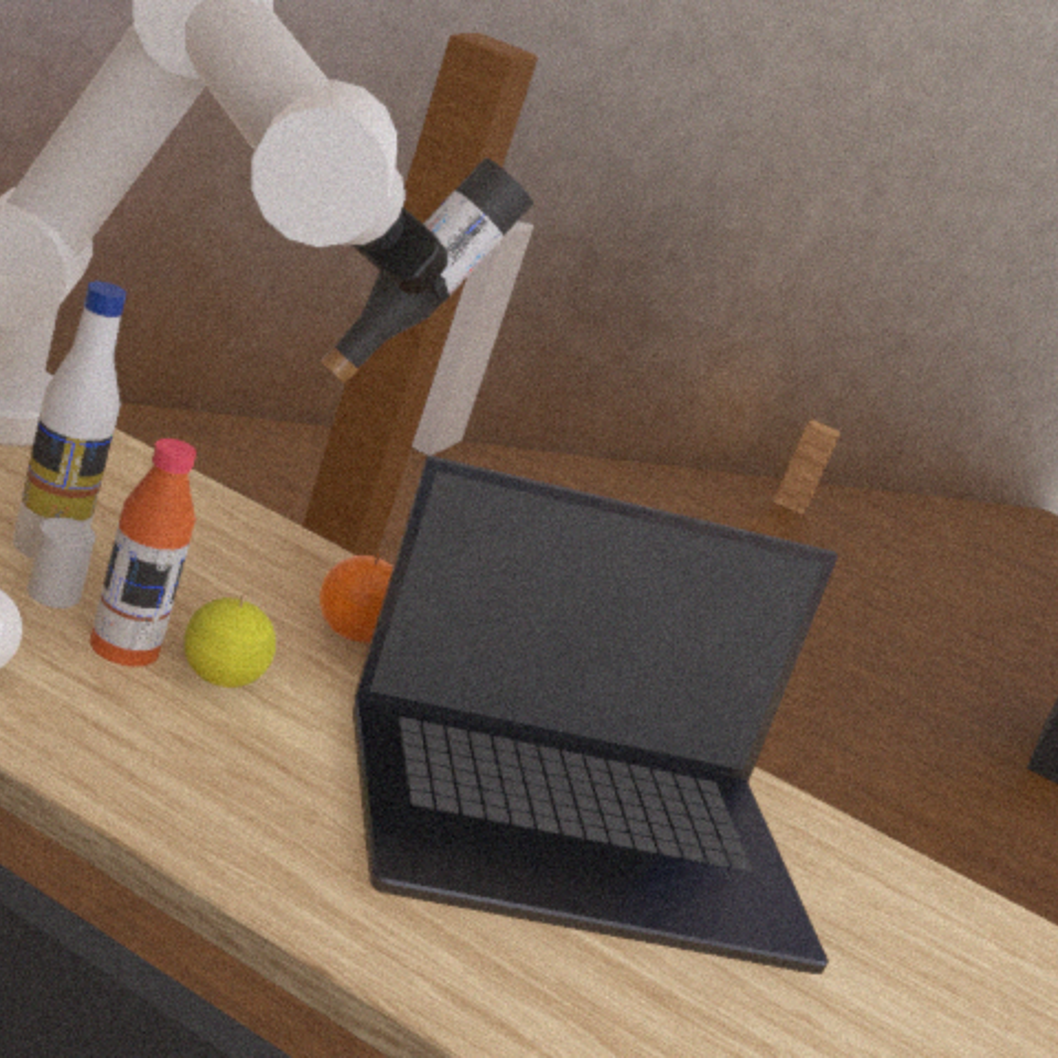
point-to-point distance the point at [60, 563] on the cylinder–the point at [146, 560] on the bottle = 10 cm
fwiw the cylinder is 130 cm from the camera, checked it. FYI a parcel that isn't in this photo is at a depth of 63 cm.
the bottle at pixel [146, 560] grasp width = 5 cm
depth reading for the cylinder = 130 cm
